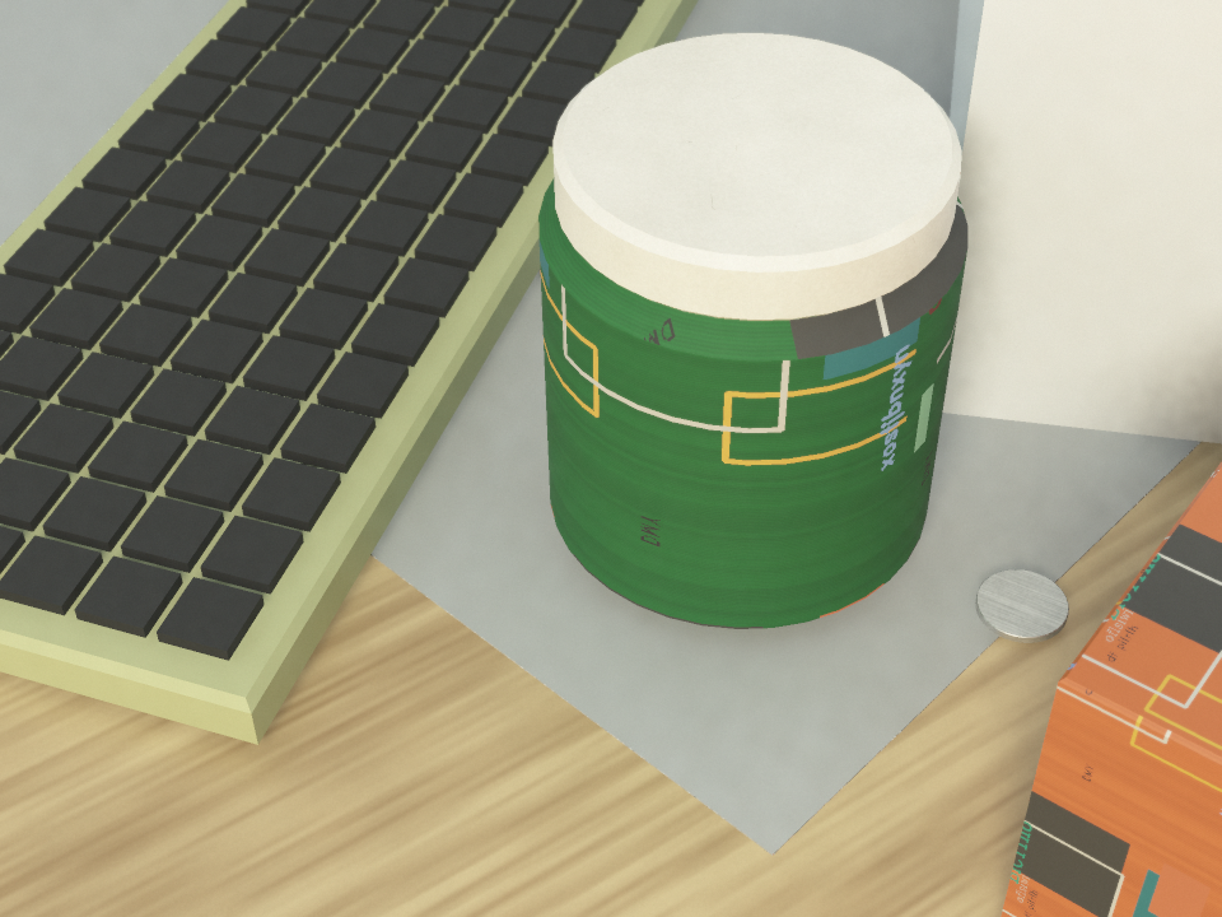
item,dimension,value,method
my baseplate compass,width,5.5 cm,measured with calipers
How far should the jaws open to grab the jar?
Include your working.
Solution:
Depth: about 37.7 cm
Edge pixels: (544, 331), (954, 331)
Span in the image = 954 - 544 = 410 px
Focal length: about 1900 px
Real span = depth * span in the image / focal length = 37.7 * 410 / 1900 = 8.1 cm
